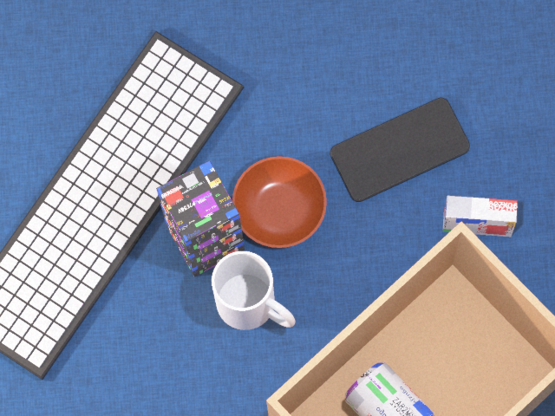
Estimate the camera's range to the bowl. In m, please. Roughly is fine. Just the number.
2.7
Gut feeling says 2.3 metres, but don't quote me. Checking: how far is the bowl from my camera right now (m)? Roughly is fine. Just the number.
2.7
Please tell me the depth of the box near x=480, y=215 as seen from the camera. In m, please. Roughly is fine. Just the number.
2.6
